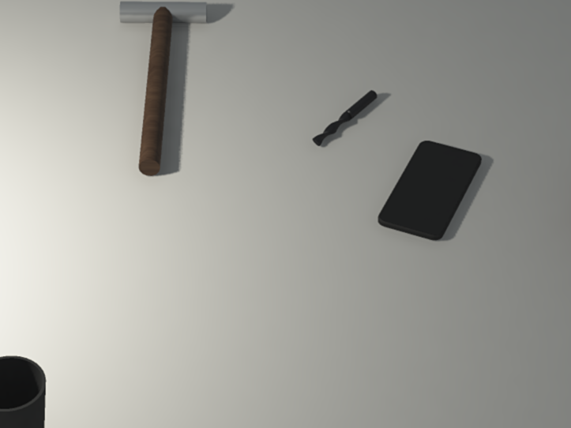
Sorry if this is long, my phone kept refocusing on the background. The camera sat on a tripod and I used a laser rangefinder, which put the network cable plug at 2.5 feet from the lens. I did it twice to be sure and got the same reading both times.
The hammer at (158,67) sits 7 feet from the camera.
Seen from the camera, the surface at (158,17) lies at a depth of 7.2 feet.
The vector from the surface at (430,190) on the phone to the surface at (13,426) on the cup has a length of 2 feet.
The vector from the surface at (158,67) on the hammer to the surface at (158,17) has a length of 0.3 feet.
